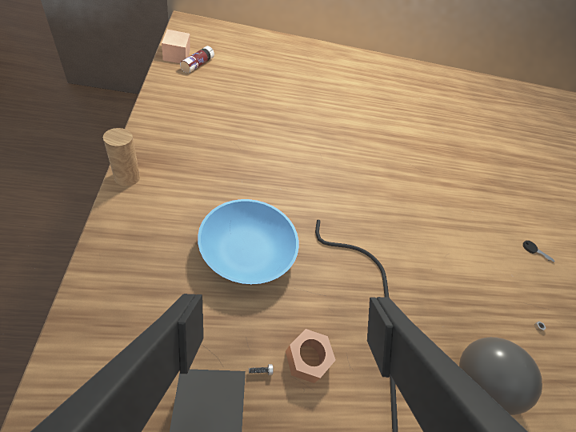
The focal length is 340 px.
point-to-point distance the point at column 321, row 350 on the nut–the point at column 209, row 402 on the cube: 118 millimetres.
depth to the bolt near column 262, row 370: 306 millimetres.
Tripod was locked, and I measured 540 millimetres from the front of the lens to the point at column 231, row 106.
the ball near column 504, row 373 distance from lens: 294 millimetres.
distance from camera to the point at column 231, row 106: 540 millimetres.
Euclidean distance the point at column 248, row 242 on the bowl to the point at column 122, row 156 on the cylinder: 166 millimetres.
